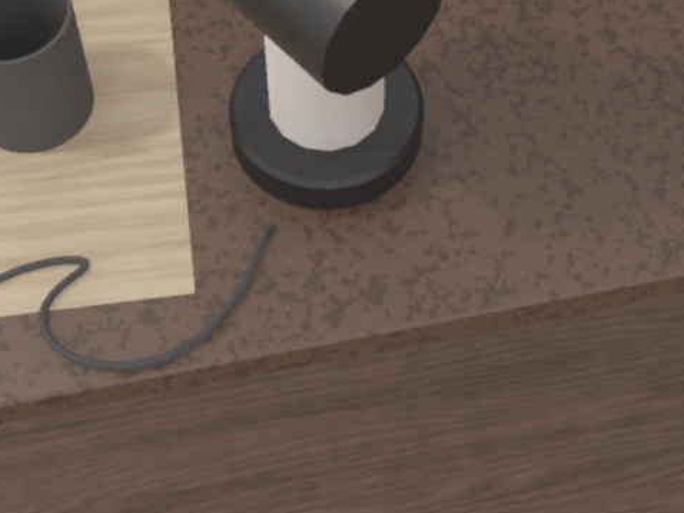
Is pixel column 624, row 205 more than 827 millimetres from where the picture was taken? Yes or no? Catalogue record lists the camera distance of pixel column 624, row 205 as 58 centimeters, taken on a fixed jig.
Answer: No
